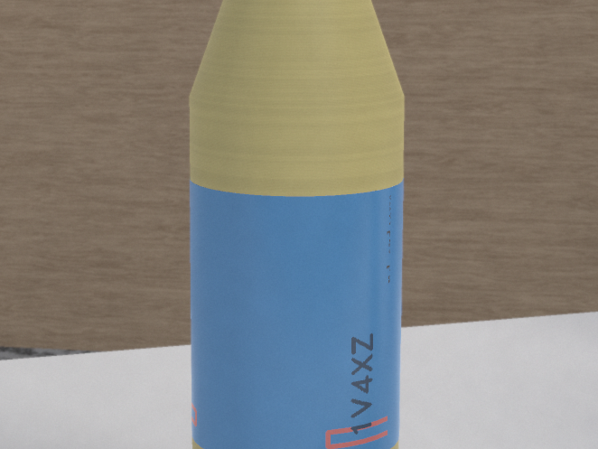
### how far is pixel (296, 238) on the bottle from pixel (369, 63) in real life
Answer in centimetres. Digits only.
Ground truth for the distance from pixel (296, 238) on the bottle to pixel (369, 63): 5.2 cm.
5.2

